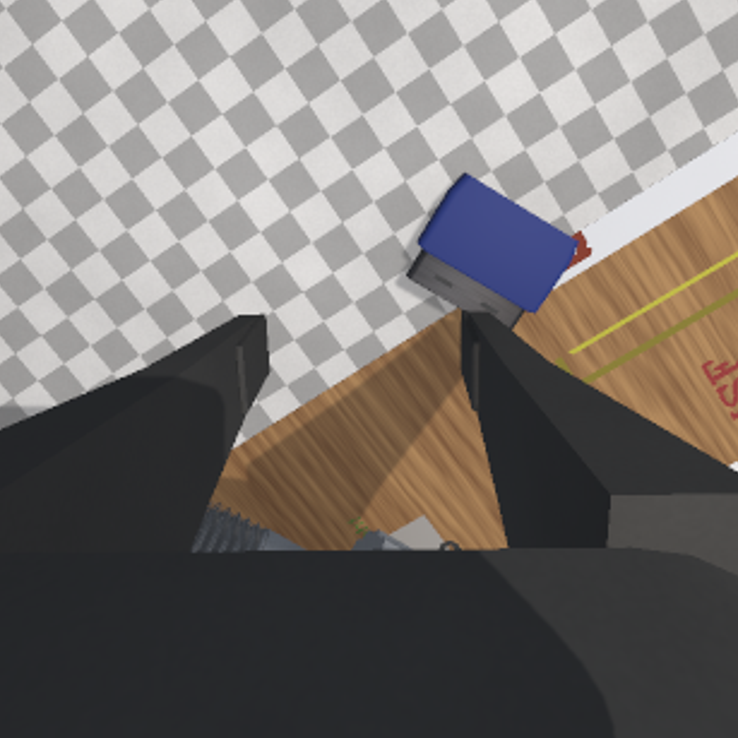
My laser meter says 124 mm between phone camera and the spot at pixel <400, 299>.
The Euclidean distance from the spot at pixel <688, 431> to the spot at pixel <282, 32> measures 133 mm.
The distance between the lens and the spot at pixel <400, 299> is 124 mm.
